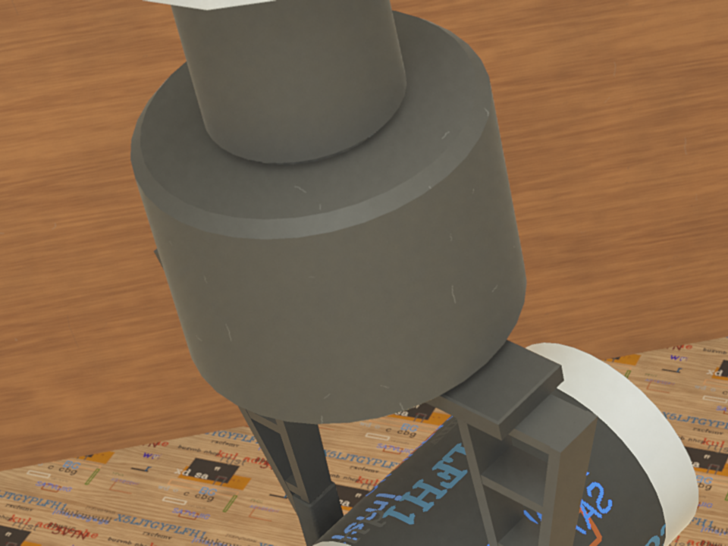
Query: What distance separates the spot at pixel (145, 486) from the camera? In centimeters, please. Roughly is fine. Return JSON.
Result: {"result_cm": 243}
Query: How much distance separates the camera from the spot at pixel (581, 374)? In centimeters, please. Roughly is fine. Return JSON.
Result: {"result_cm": 67}
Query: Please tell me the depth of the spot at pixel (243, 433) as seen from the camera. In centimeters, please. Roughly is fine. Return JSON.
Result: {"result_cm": 249}
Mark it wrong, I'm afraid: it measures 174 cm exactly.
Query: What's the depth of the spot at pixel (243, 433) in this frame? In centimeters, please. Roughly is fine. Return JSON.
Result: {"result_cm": 174}
